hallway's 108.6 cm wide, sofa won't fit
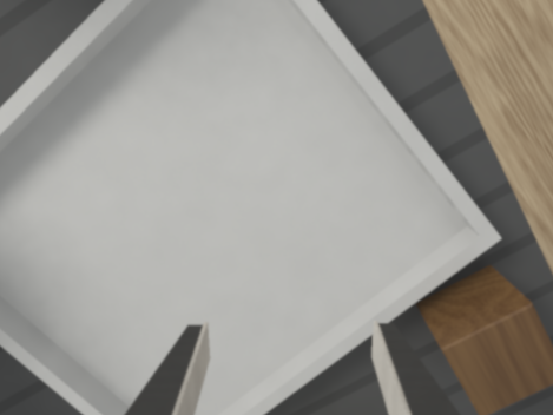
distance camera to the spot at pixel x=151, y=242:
21.5 cm
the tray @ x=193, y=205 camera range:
21 cm
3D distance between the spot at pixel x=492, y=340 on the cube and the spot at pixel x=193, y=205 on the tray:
14.2 cm
